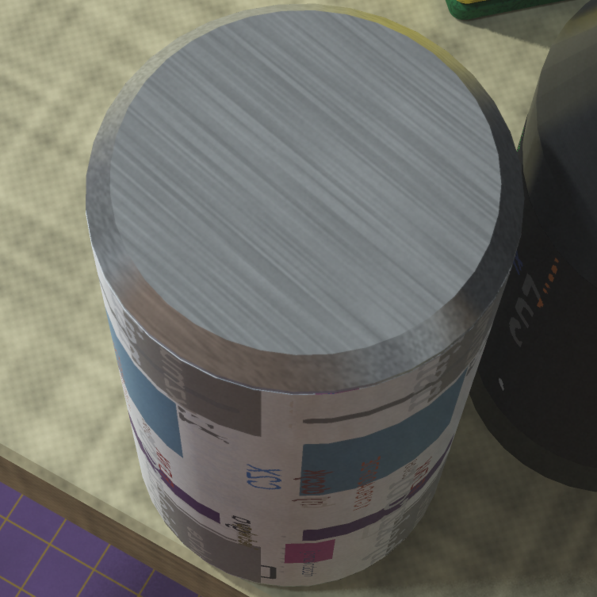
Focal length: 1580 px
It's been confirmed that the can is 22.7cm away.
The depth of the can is 22.7cm.
